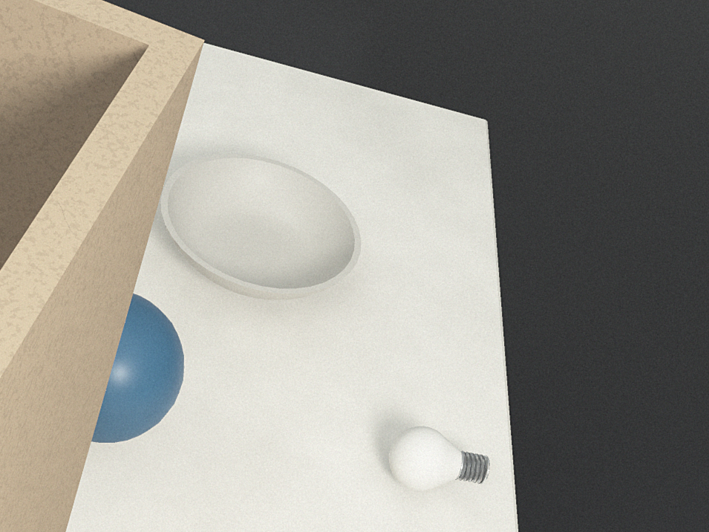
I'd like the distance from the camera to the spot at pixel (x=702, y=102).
~2.379 metres
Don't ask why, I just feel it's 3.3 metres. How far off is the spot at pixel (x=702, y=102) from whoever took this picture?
~2.379 metres
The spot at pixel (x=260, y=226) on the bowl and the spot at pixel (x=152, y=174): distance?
~0.297 metres
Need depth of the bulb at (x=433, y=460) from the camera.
~0.565 metres
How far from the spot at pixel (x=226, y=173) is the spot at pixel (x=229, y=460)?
~0.156 metres
